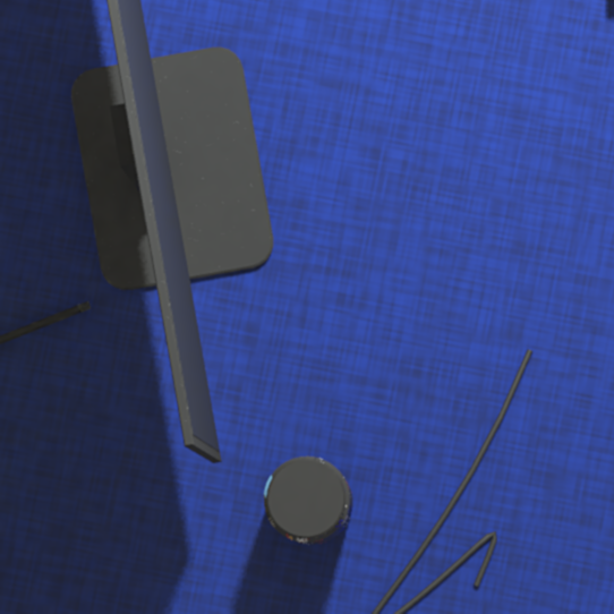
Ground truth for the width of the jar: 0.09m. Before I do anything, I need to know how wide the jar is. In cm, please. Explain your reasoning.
Actual size = 9.0 cm, as given
No estimate is needed, so the answer is 9.0 cm.
